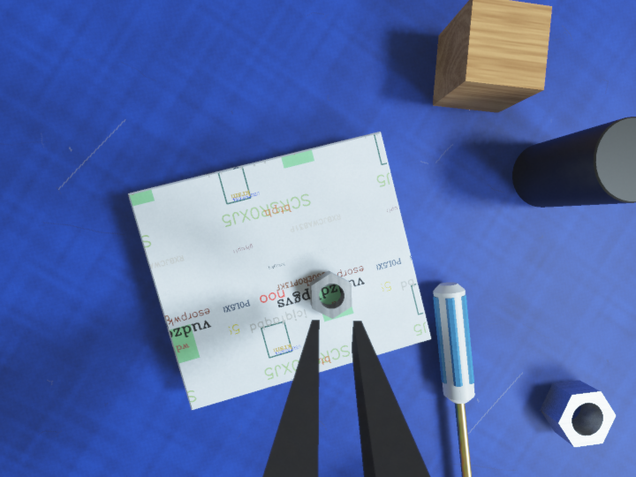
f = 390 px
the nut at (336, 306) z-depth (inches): 6
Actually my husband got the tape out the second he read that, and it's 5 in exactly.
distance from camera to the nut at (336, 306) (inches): 5
